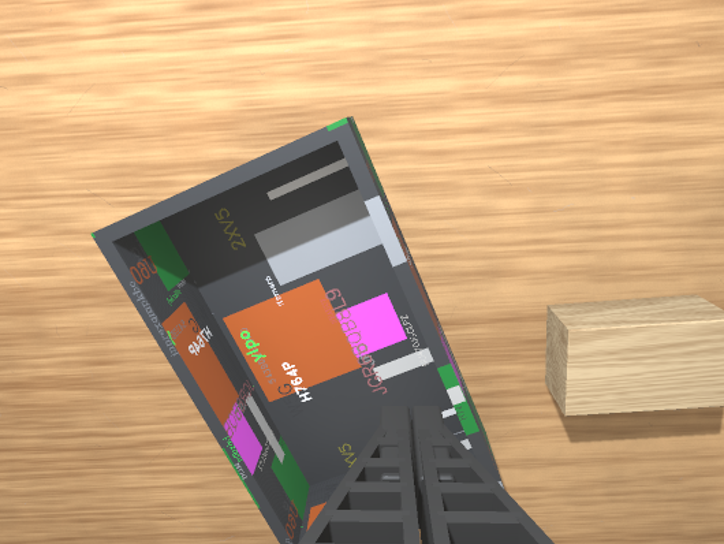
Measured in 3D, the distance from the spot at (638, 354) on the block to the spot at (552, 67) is 16.1 cm.
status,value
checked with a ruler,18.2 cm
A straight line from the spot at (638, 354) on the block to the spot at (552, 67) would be 18.2 cm long.
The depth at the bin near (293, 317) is 35.4 cm.
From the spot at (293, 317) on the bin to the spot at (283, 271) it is 3.4 cm.
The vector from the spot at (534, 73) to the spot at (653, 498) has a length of 33.4 cm.
